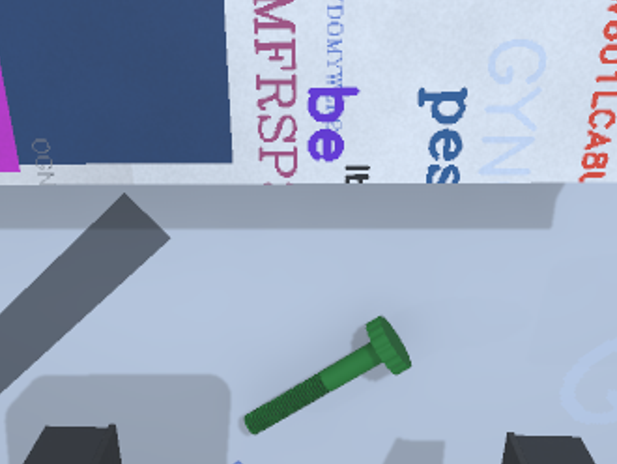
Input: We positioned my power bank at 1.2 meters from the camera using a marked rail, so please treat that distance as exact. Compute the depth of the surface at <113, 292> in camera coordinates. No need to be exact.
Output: 0.16 meters
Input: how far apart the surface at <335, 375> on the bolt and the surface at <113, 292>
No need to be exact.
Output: 0.06 meters
